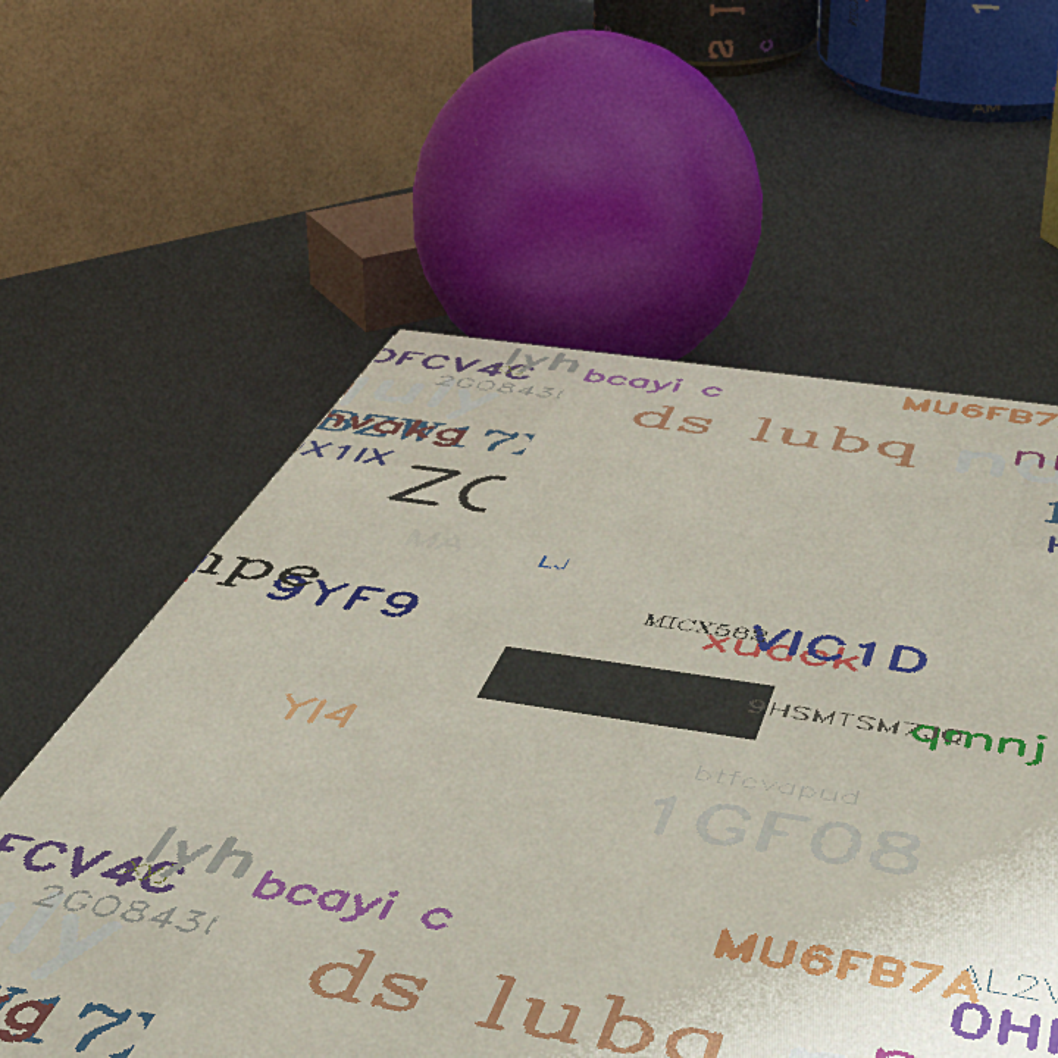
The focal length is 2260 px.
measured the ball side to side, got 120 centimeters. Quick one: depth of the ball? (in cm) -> 34 centimeters
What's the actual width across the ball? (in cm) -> About 5 centimeters, going by the photo. Is 120 centimeters a typo?
